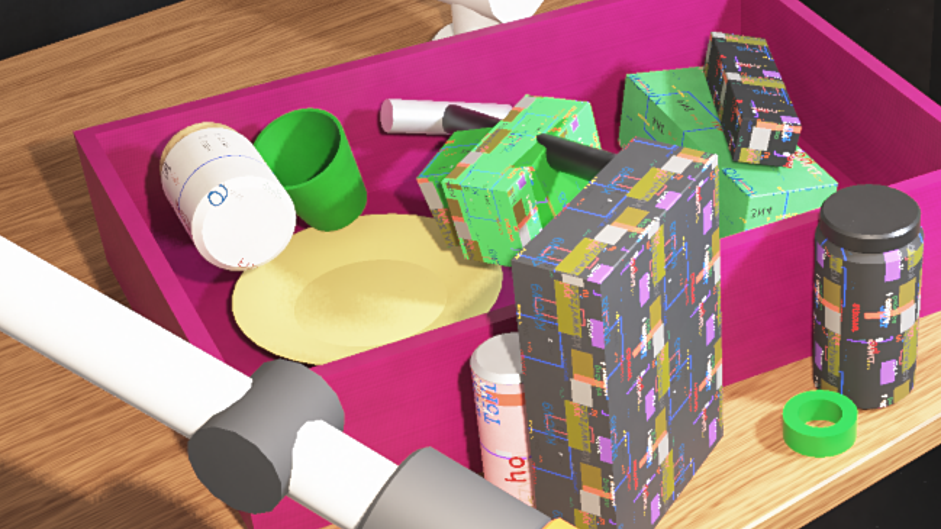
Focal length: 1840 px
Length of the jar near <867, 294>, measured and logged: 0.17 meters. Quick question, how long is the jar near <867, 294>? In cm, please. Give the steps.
Actual span = 17.0 cm (as stated)
No estimate is needed, so the answer is 17.0 cm.
